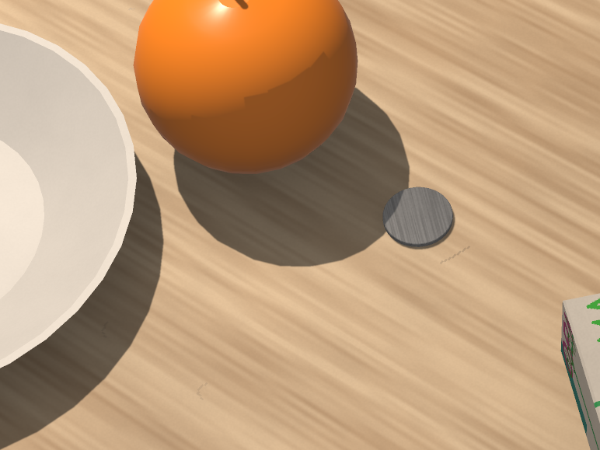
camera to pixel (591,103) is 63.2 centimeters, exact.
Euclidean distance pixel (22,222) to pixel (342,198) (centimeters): 9.7
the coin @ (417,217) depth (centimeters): 61.1
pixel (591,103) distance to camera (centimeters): 63.2
